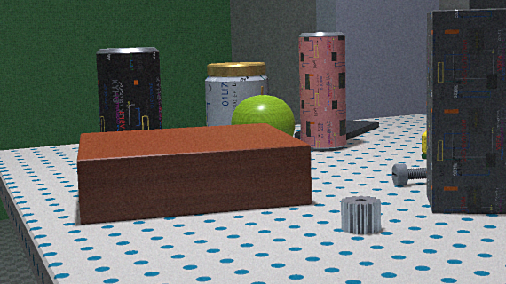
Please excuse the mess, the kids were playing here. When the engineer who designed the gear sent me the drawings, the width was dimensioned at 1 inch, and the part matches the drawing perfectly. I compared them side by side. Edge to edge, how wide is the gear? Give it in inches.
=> That's given as 1 inch.
